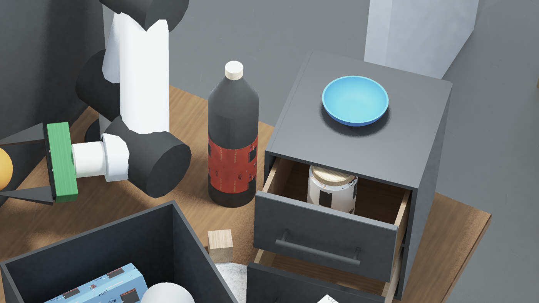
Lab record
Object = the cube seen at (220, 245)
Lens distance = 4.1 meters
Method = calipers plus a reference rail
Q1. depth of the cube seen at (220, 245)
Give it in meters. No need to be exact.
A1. 4.1 meters

